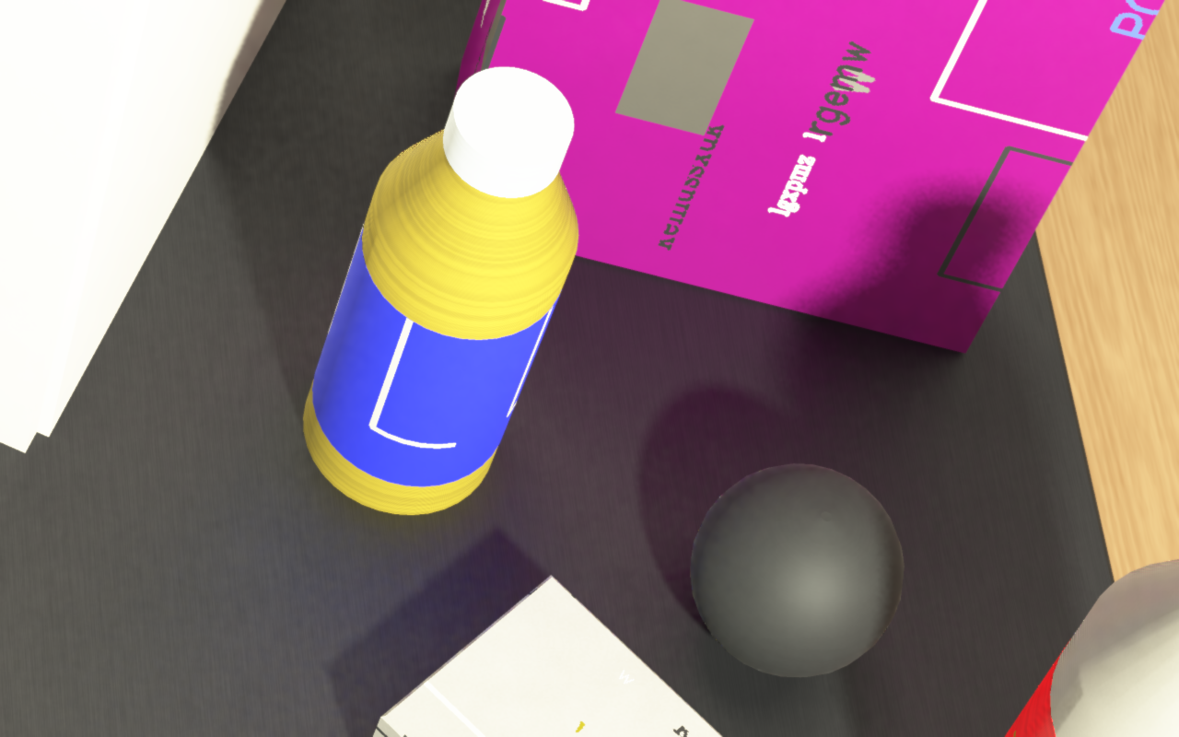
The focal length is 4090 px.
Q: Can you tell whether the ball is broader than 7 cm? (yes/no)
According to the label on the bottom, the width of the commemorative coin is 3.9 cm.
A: no
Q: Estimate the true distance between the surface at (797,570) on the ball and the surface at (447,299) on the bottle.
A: about 12 cm
